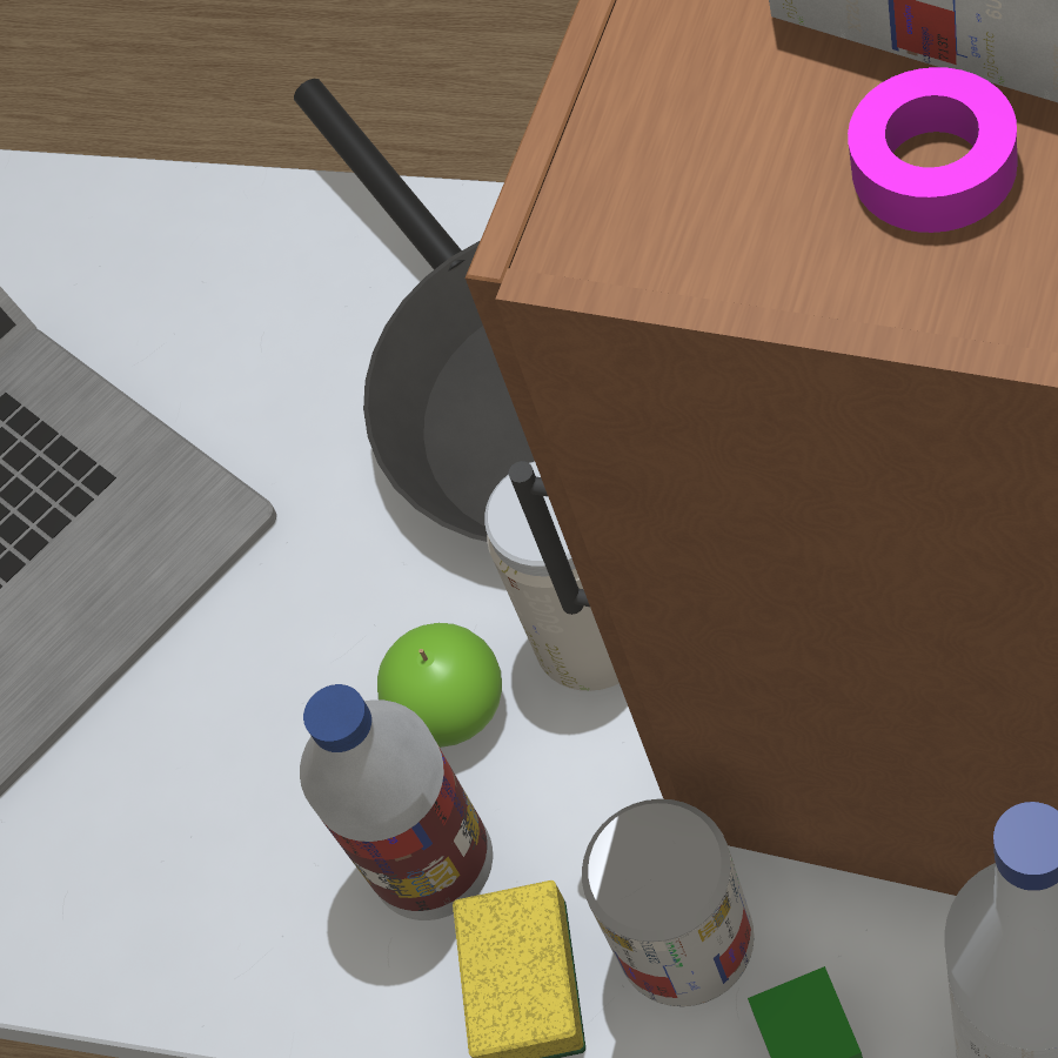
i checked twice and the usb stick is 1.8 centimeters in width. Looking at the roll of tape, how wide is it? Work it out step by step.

Depth ≈ 71.8 cm
Endpoints: (849, 149), (1016, 149)
Span in the image = 1016 - 849 = 167 px
Focal length ≈ 2110 px
Real span = depth × span in the image / focal length = 71.8 × 167 / 2110 = 5.7 cm
